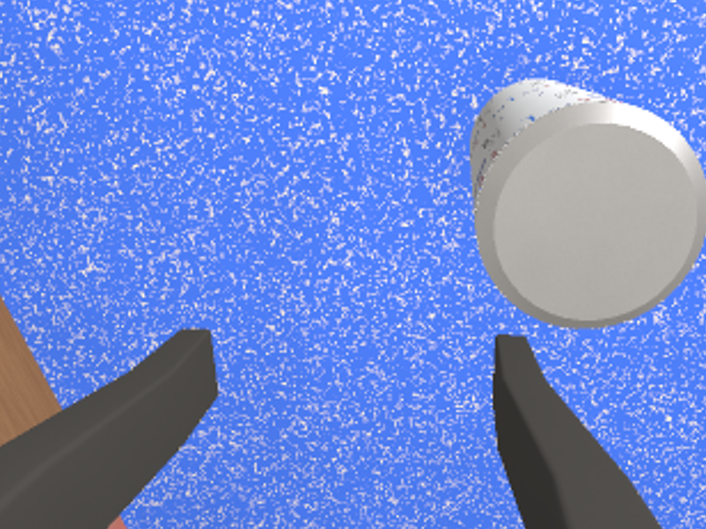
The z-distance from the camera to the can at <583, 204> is 0.14 metres.
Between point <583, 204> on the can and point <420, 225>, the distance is 0.146 metres.
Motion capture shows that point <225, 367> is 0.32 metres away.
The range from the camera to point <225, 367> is 0.32 metres.
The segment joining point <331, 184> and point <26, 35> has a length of 0.13 metres.
